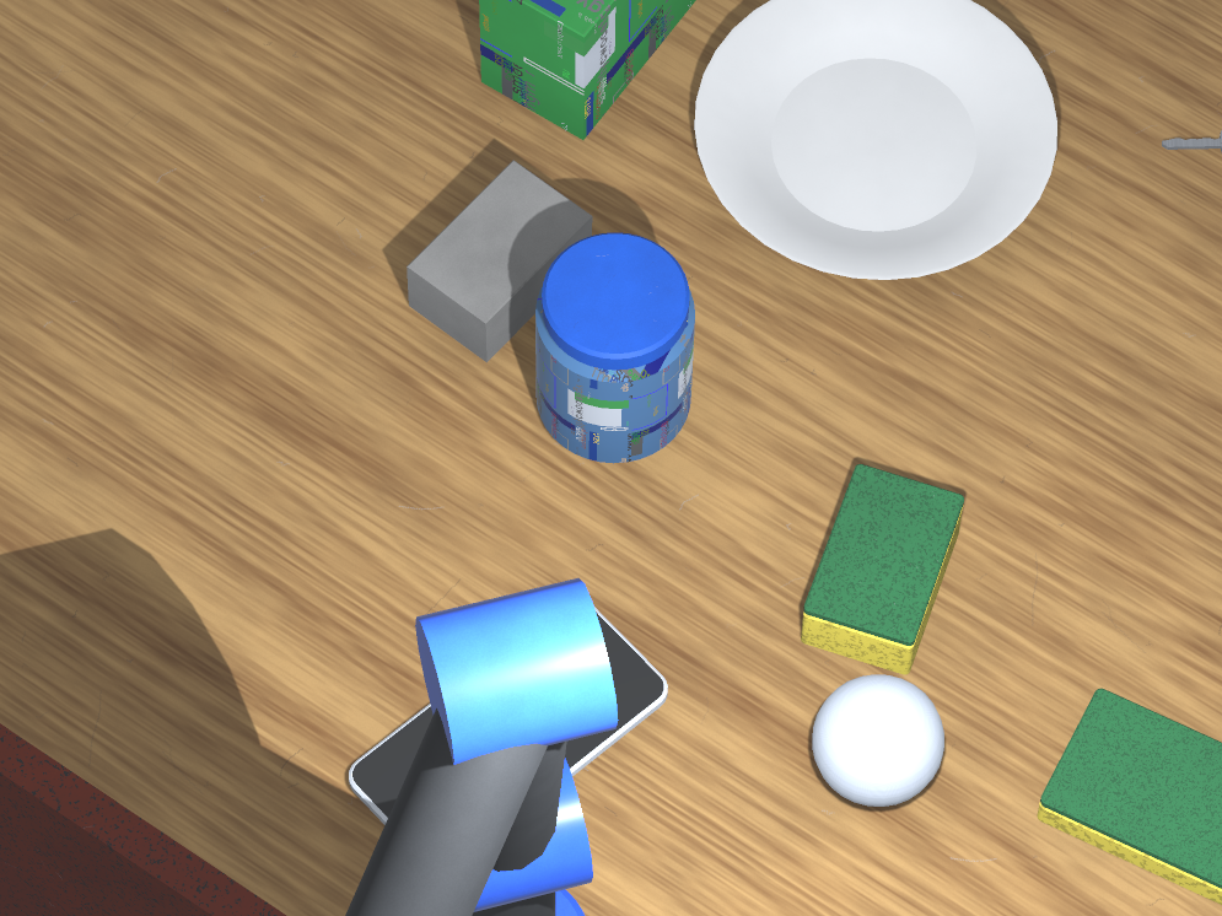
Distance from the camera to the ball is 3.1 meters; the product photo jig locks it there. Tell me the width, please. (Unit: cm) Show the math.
Distance from the camera ≈ 310.0 cm (from the question)
Opposite edges: (812, 740), (943, 740)
Size in the image = 943 - 812 = 131 px
Focal length ≈ 4680 px
Actual size = distance from the camera × size in the image / focal length = 310.0 × 131 / 4680 = 8.7 cm
